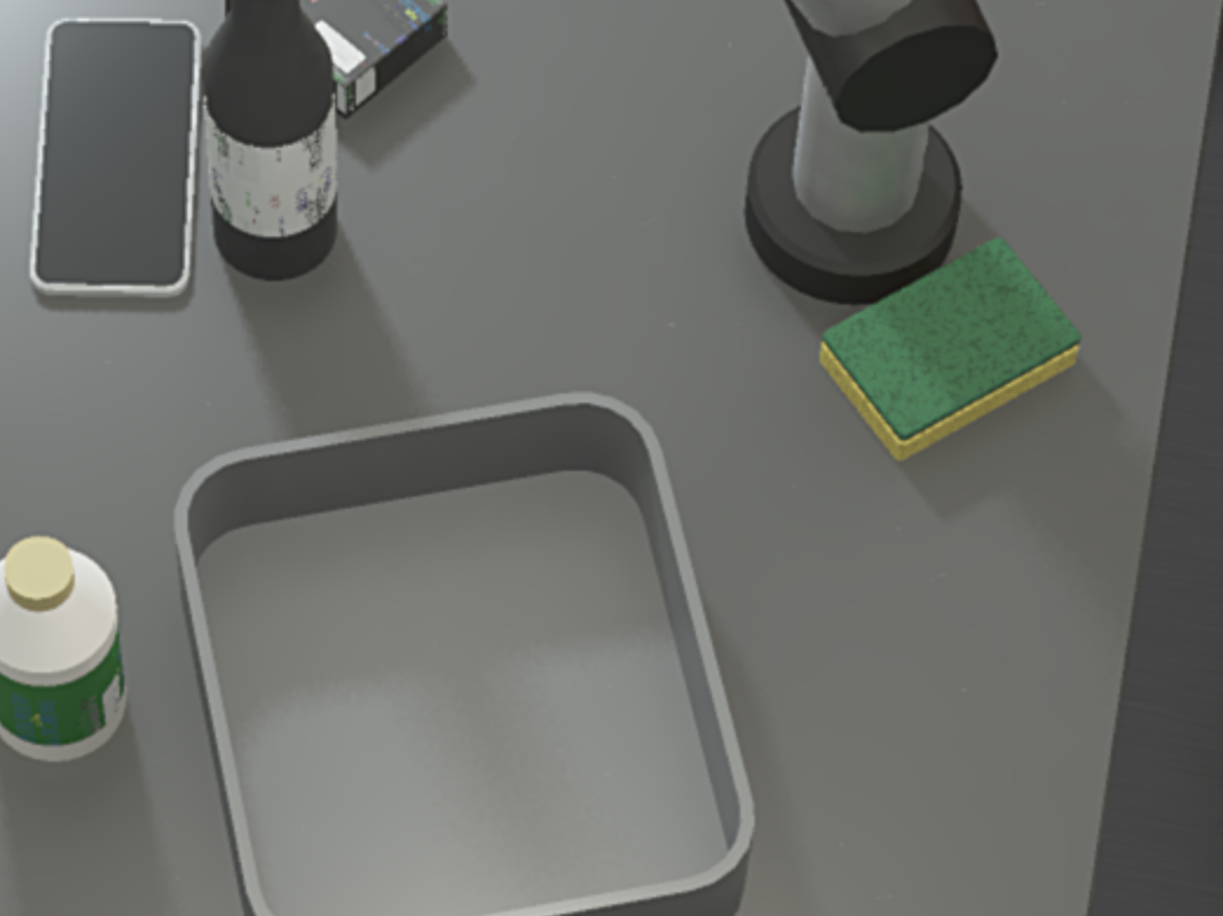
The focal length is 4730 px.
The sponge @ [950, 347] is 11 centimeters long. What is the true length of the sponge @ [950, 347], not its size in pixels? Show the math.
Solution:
True span = 11.0 cm (from the question)
There's nothing to calculate: the length is 11.0 cm.
